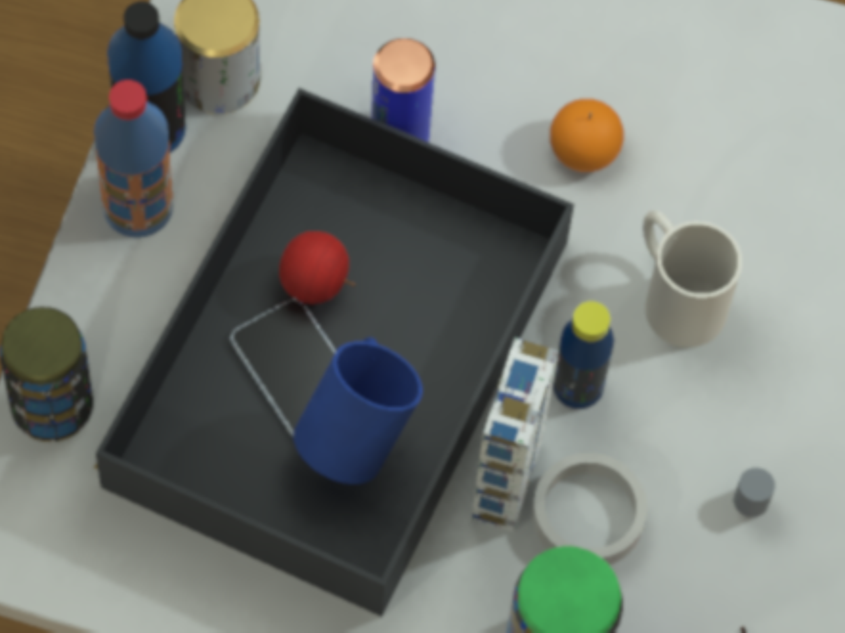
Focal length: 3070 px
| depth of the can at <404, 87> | 8.5 ft |
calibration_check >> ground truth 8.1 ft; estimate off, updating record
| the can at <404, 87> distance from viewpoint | 8.1 ft |
